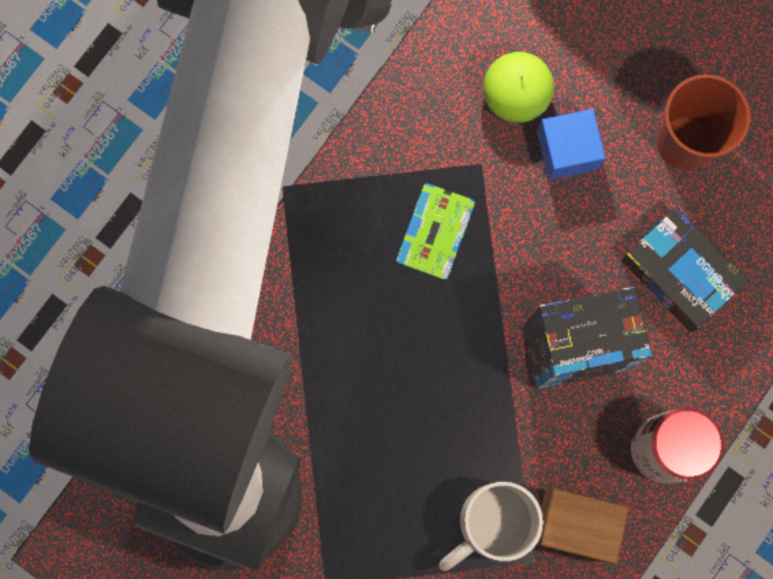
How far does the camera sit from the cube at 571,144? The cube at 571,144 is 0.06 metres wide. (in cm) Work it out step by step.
True span = 6.0 cm (given)
Opposite edges: (541, 151), (599, 138)
Span in pixels = sqrt((599 - 541)**2 + (151 - 138)**2) = 59 px
Focal length ~ 1610 px
Distance from the camera = focal length * true span / span in pixels = 1610 * 6.0 / 59 = 163.7 cm
